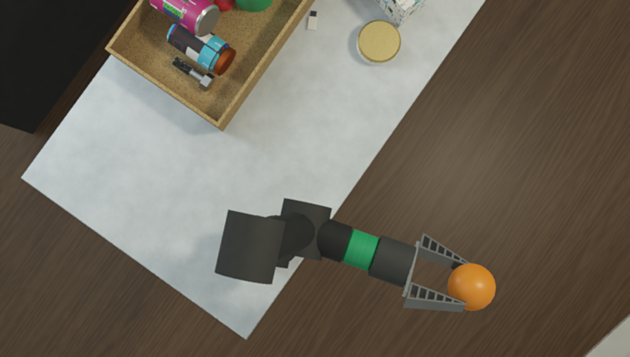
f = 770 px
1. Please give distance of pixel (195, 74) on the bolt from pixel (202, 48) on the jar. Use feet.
approx. 0.2 ft
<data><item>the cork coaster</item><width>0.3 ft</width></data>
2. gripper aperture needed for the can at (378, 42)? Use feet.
approx. 0.3 ft
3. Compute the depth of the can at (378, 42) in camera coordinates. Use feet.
approx. 4.9 ft
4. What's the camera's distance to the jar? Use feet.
approx. 4.8 ft
